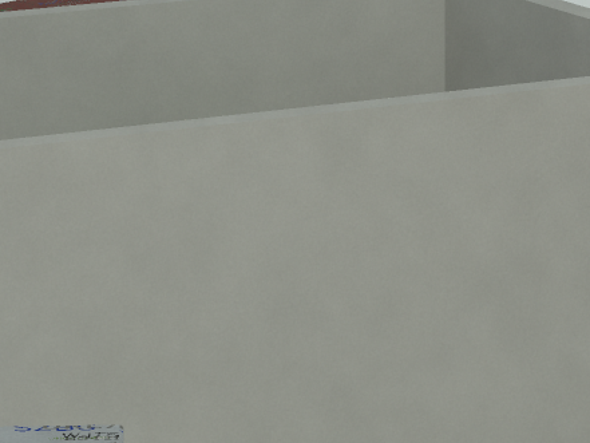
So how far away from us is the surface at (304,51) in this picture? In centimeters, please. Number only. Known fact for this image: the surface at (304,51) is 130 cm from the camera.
130

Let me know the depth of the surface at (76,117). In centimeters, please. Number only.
126.7

